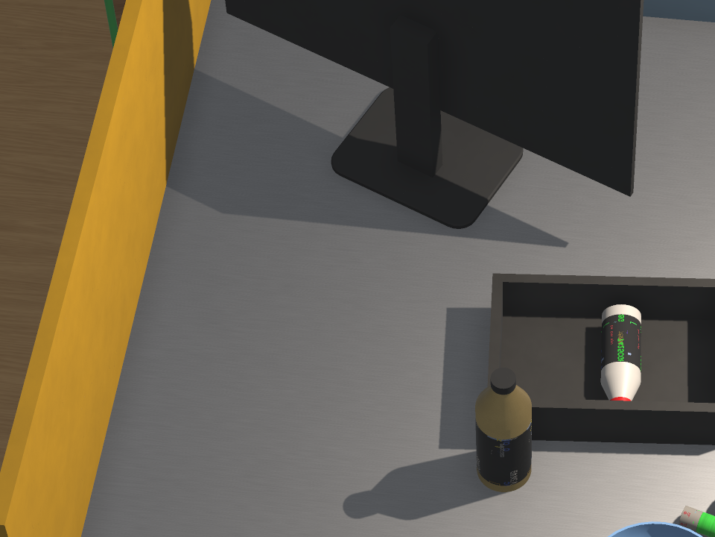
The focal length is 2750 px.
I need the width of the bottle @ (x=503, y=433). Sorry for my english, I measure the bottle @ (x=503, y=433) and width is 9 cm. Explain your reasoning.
True size ~ 9.0 cm (as stated)
There's nothing to calculate: the width is 9.0 cm.
